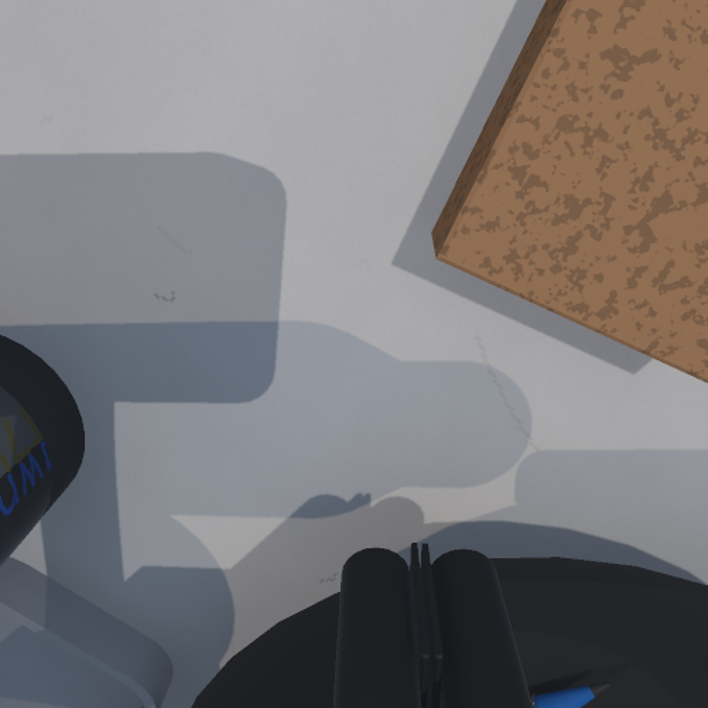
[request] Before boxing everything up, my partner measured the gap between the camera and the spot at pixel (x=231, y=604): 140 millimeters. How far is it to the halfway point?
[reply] 70 millimeters
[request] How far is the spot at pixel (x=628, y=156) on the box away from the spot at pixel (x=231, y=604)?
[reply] 116 millimeters
